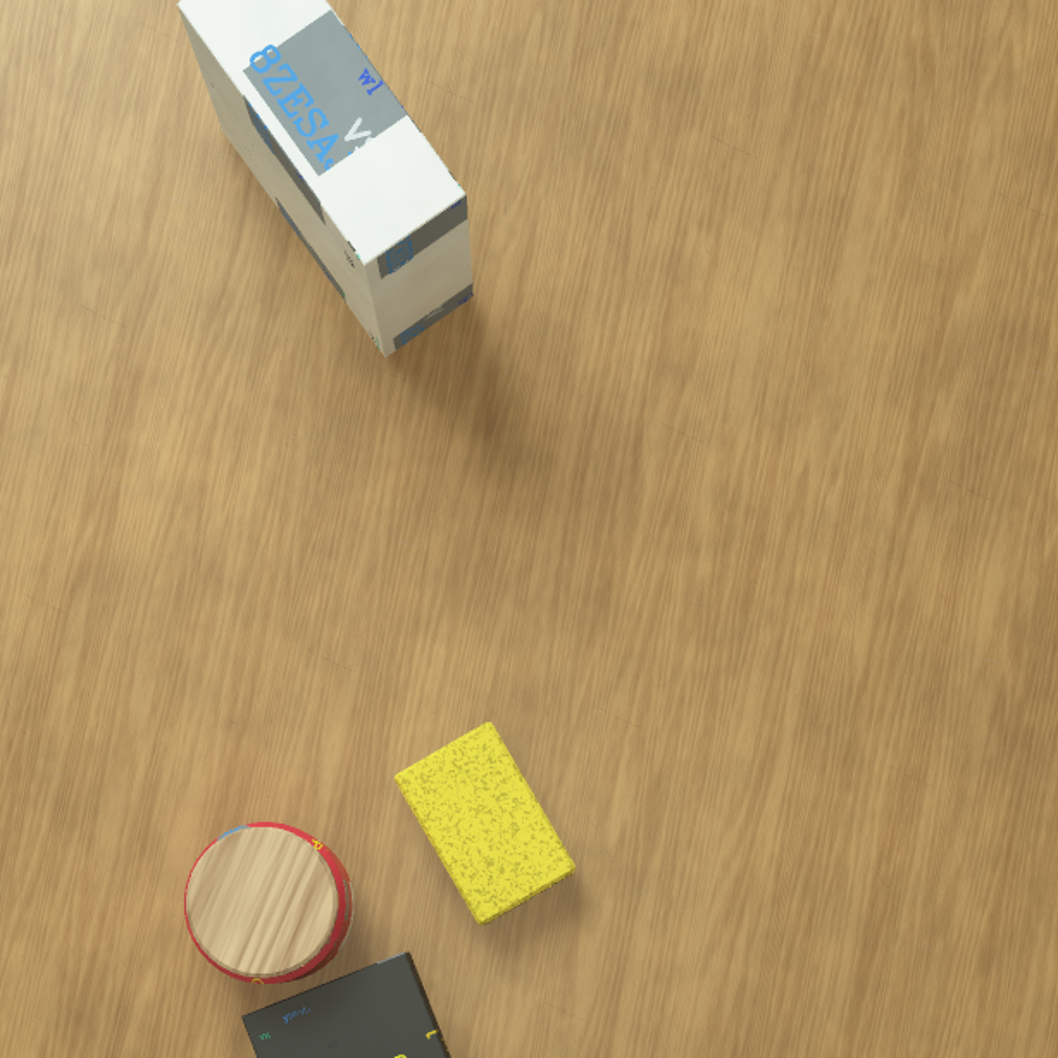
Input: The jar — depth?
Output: About 1.36 meters.
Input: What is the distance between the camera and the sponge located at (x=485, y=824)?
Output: About 1.43 meters.
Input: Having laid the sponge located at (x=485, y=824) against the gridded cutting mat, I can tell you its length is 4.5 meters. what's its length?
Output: 4.5 meters can't be right. It looks like about 0.09 meters.
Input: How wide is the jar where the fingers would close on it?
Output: About 0.09 meters.
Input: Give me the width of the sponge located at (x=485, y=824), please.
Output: About 0.06 meters.
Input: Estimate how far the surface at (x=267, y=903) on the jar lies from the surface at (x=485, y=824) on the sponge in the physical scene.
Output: About 0.13 meters.
